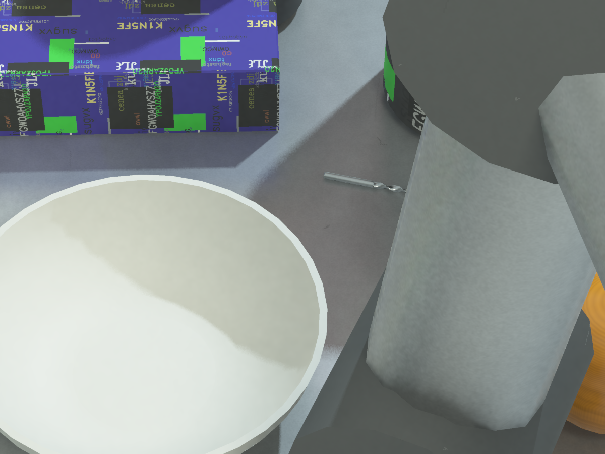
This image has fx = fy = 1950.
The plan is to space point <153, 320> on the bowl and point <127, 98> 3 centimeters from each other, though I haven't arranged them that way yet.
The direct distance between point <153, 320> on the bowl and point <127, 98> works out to 11 centimeters.
